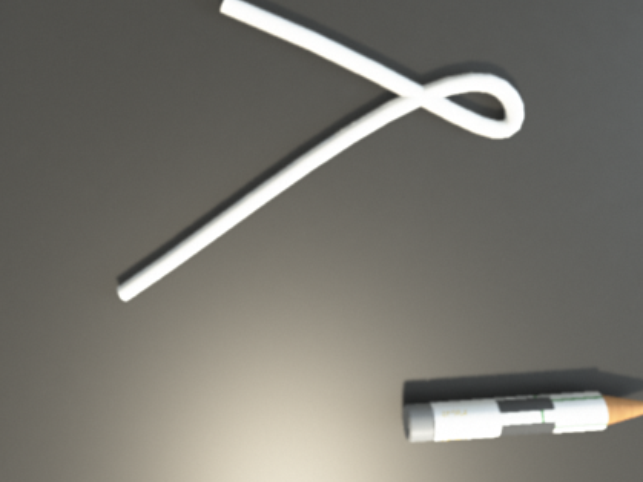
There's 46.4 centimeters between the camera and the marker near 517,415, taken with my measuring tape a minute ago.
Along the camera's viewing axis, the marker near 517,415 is 46.4 centimeters out.
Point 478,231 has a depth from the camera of 45.1 centimeters.
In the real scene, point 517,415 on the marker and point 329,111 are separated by 22.2 centimeters, point to point.
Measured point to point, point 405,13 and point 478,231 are 13.5 centimeters apart.
